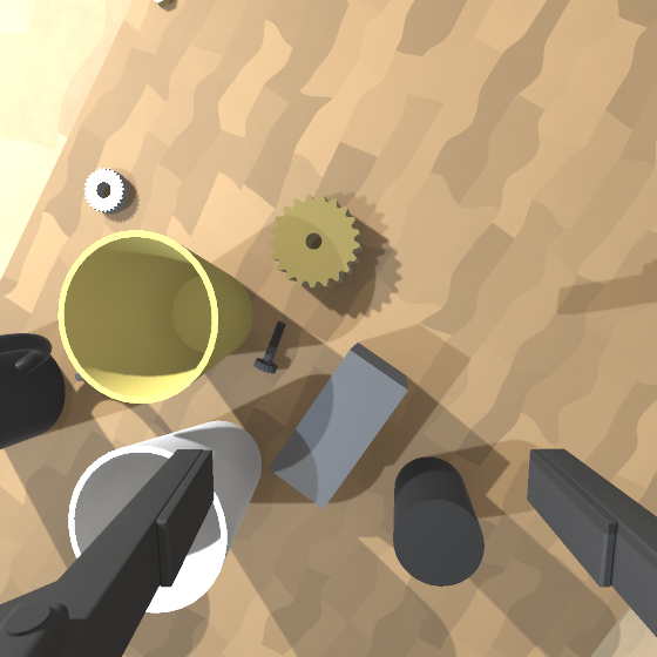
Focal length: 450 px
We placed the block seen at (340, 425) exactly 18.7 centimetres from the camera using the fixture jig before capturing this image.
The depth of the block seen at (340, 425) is 18.7 centimetres.
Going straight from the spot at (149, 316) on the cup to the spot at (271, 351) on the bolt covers 6.1 centimetres.
